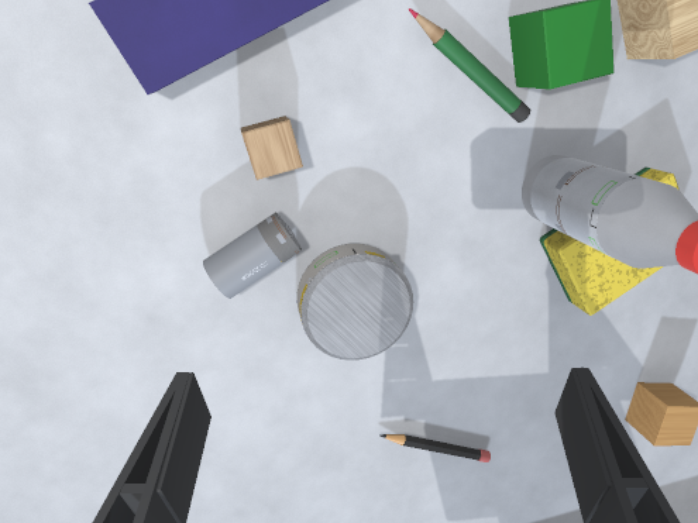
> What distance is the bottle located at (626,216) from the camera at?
0.329 m
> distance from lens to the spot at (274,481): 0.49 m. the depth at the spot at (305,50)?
0.38 m
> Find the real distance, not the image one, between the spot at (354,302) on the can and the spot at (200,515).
0.237 m
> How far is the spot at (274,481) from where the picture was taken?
0.49 m
